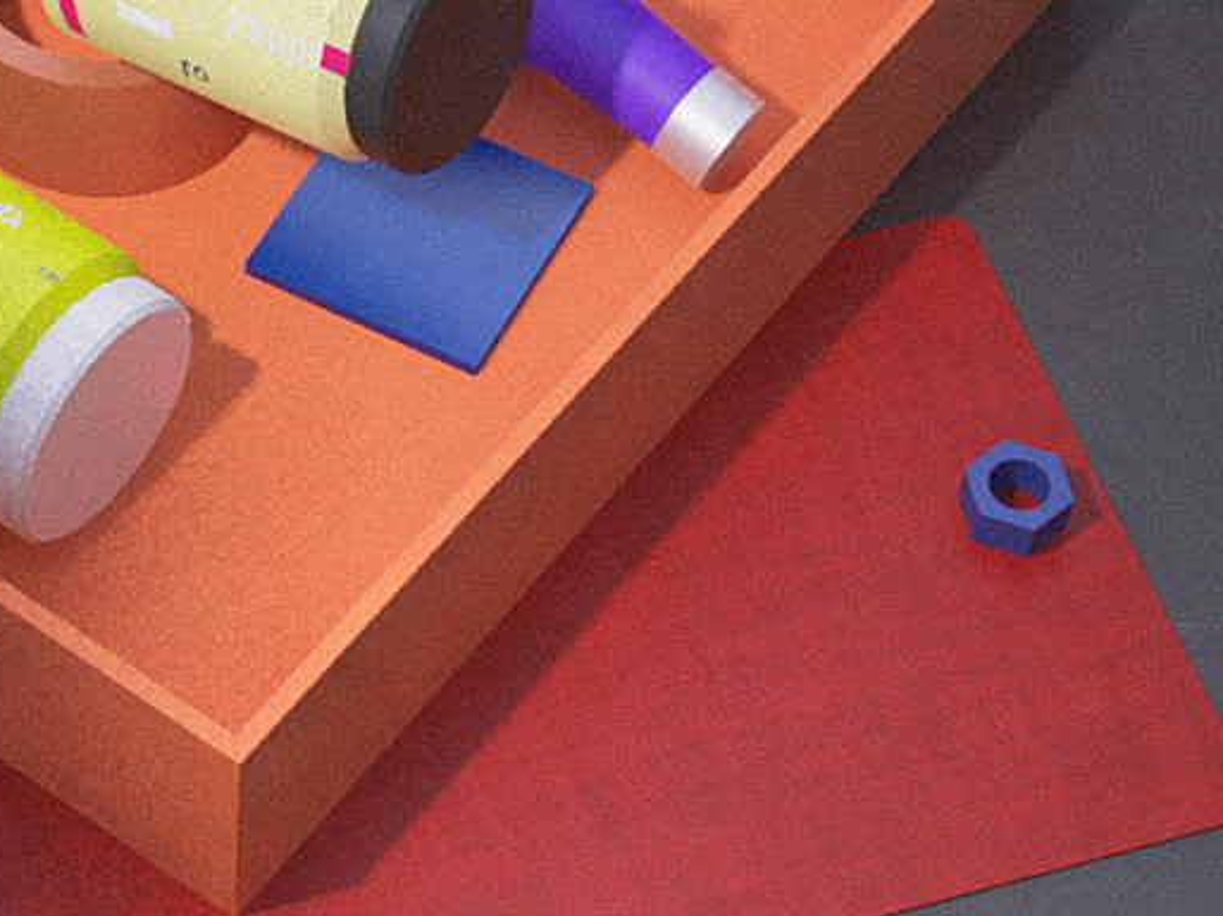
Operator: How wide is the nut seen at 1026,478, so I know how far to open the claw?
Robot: ~2.9 centimeters
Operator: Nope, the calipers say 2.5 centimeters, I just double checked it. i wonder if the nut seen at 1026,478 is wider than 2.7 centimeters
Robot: No
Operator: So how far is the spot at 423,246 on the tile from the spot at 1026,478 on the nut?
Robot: ~15.1 centimeters
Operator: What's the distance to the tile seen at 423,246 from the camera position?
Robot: ~105.1 centimeters
